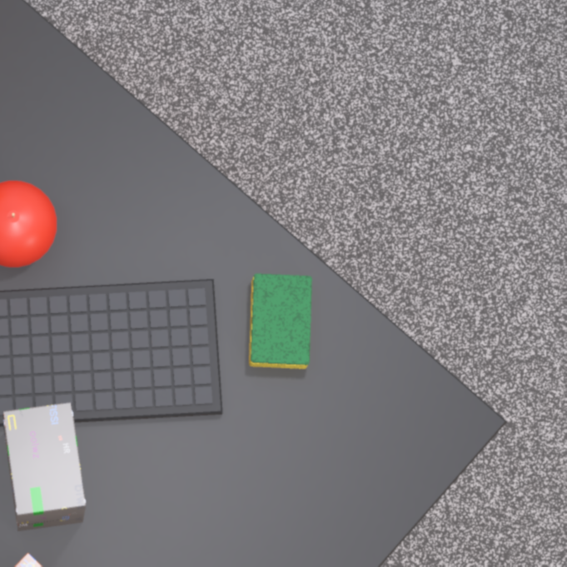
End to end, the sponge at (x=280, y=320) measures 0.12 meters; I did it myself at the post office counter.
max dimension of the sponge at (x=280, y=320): 0.12 meters
